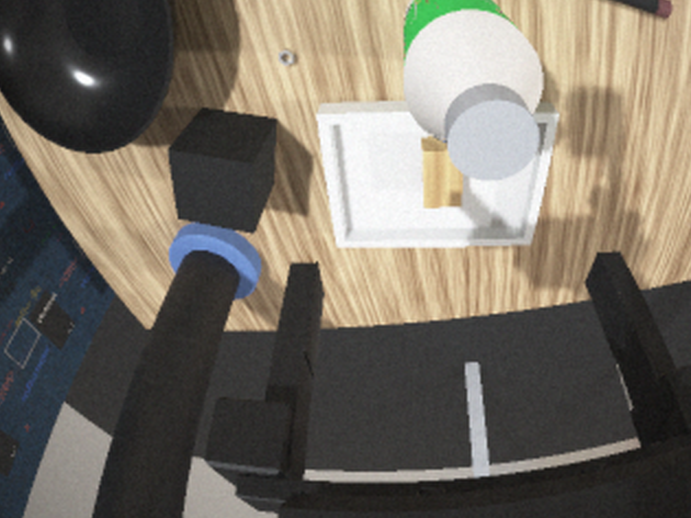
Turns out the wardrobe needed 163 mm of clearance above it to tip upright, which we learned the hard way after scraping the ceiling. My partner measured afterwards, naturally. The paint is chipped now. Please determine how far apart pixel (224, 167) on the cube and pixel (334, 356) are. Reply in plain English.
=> The straight-line distance between pixel (224, 167) on the cube and pixel (334, 356) is 2204 mm.
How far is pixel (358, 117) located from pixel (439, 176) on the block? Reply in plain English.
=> The straight-line distance between pixel (439, 176) on the block and pixel (358, 117) is 69 mm.
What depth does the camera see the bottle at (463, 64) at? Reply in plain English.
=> Measured from the camera, the bottle at (463, 64) is 130 mm away.
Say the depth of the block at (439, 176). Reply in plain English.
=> Measured from the camera, the block at (439, 176) is 281 mm away.
